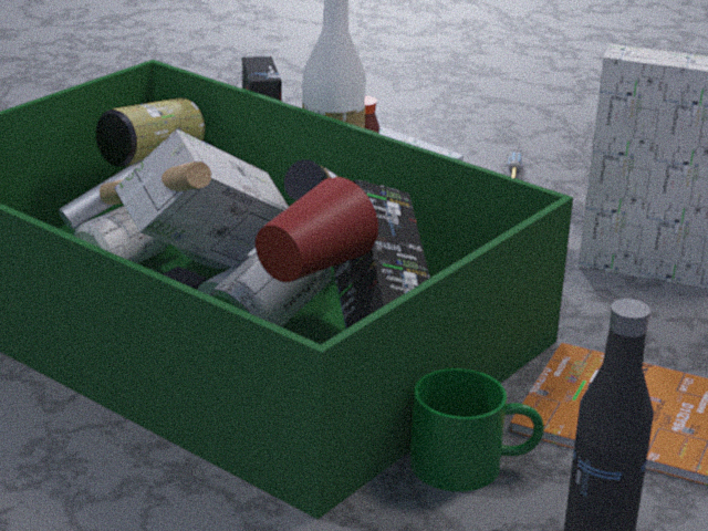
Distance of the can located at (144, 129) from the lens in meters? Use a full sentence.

The scene depth at the can located at (144, 129) is 1.602 m.

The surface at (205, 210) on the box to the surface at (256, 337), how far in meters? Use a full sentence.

The segment joining the surface at (205, 210) on the box and the surface at (256, 337) has a length of 0.241 m.

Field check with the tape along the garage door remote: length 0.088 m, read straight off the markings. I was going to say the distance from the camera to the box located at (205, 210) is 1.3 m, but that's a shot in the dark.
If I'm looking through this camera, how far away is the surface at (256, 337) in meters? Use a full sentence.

The depth of the surface at (256, 337) is 1.192 m.

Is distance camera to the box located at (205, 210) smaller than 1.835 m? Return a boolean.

true

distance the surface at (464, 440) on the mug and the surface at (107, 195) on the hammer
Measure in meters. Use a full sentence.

The 3D distance between the surface at (464, 440) on the mug and the surface at (107, 195) on the hammer comes to 0.531 m.

